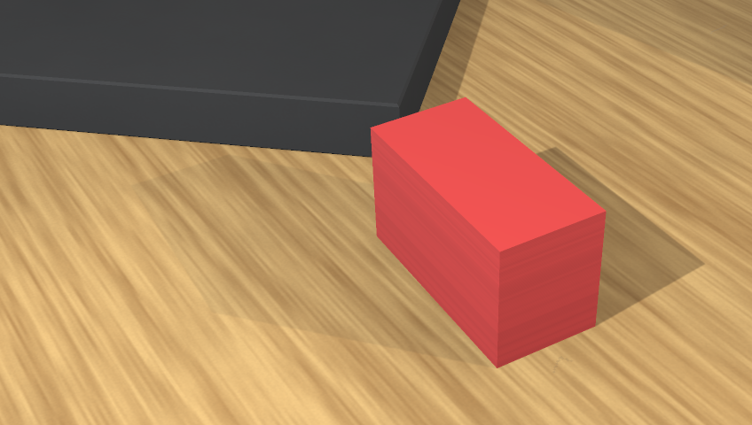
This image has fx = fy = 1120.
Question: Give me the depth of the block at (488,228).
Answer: Approximately 26.2 centimetres.

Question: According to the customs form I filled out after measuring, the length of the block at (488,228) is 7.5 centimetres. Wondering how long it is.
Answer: 7.5 centimetres.

